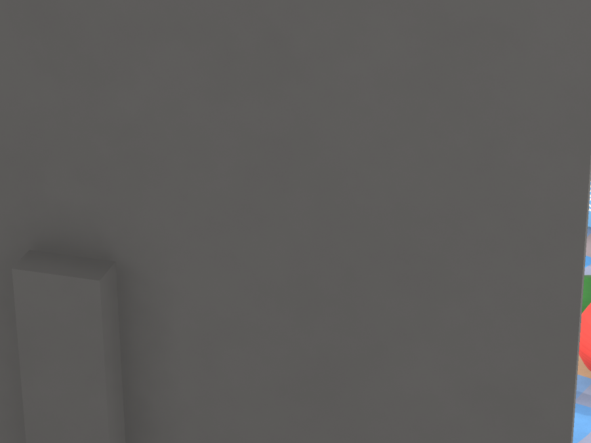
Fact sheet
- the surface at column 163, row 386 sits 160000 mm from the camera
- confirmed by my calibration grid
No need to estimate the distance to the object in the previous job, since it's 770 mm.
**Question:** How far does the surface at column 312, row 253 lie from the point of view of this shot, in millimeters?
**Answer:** Around 1052 mm.

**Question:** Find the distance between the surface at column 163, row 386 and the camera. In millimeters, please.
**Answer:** About 1122 mm, going by the photo. Is 160000 mm a typo?

